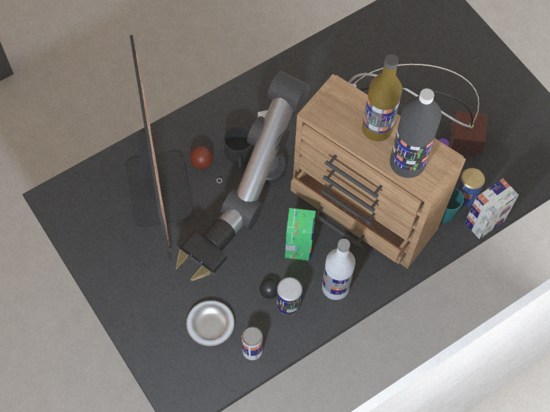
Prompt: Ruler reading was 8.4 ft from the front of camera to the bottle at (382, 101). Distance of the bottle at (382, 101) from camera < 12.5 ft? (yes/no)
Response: yes

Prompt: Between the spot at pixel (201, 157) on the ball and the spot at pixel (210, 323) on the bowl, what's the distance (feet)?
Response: 1.8

